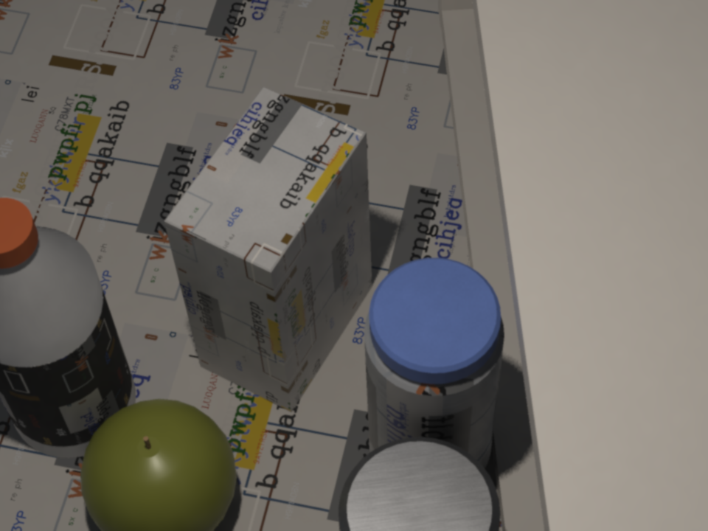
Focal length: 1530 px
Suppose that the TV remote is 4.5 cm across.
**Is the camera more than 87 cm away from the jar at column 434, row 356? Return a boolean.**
False

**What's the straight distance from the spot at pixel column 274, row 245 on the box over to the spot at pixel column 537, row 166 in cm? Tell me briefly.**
12.8 cm or so.

